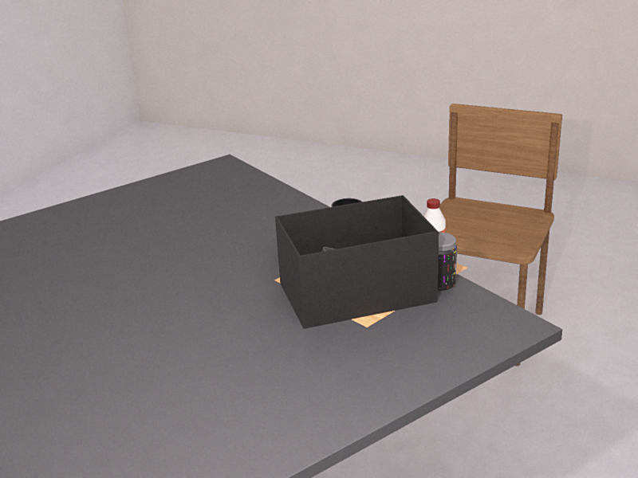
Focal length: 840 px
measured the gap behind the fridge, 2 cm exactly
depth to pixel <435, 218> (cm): 188
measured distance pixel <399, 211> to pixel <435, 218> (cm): 8
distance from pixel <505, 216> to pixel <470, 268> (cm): 62
